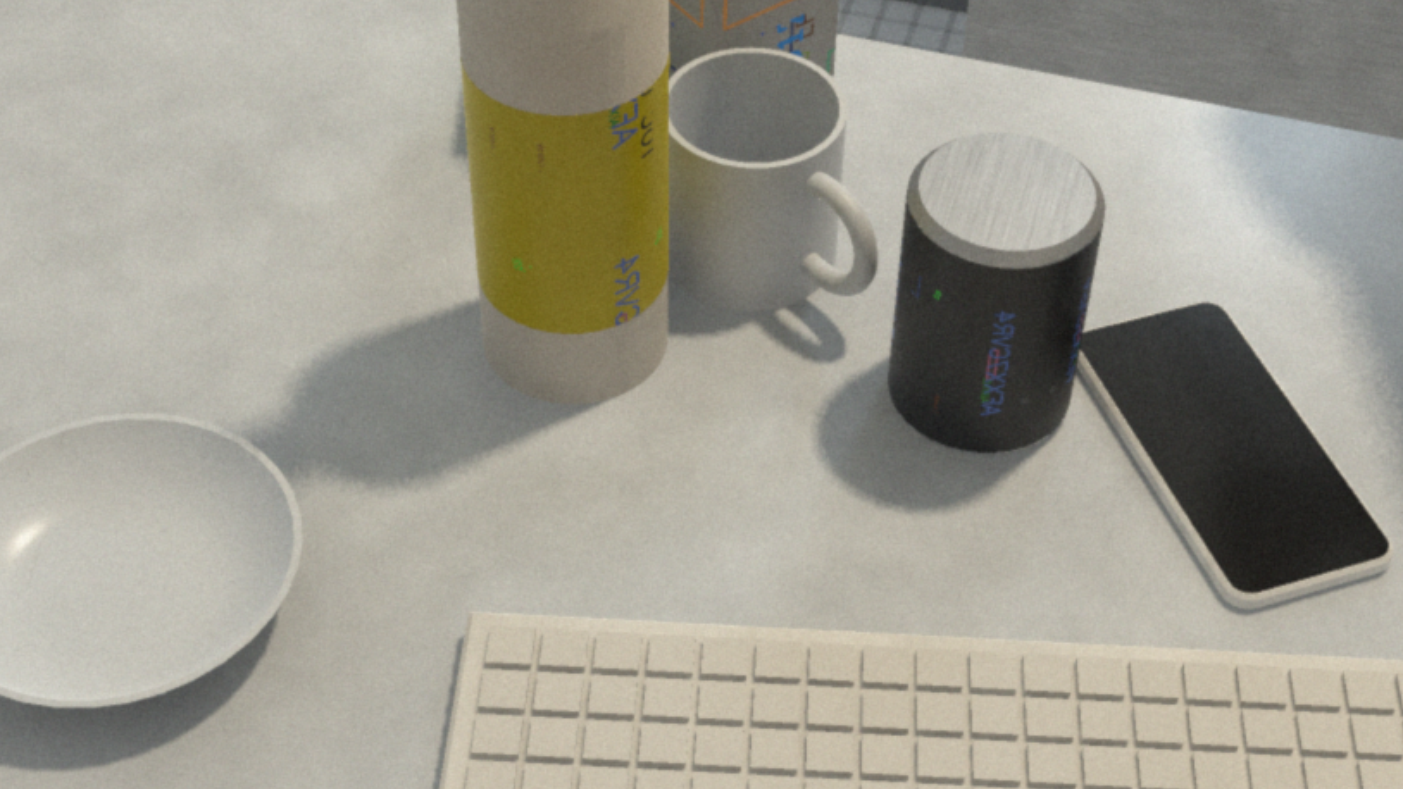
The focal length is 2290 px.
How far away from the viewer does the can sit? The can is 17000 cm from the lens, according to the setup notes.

That 17000 cm doesn't fit this picture. I'd estimate 83.8 cm.

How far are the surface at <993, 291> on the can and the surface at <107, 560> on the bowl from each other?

~34.2 cm

